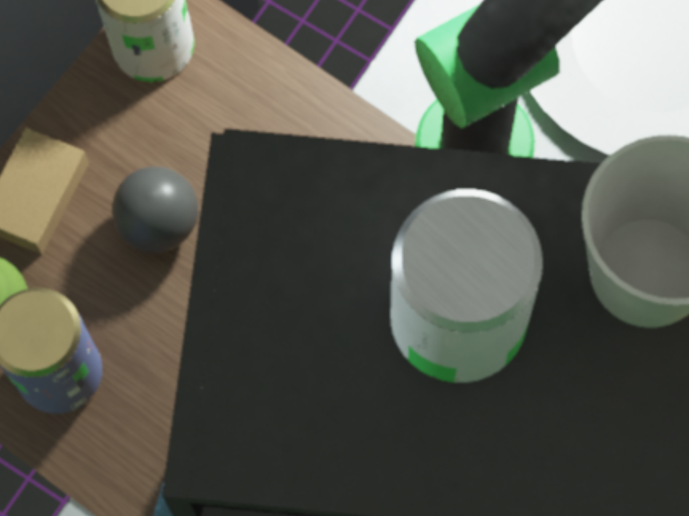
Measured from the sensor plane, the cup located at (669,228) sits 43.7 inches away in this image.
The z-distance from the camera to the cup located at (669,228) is 43.7 inches.
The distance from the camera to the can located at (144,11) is 59.4 inches.
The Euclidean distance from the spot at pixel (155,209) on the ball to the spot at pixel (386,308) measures 18 inches.
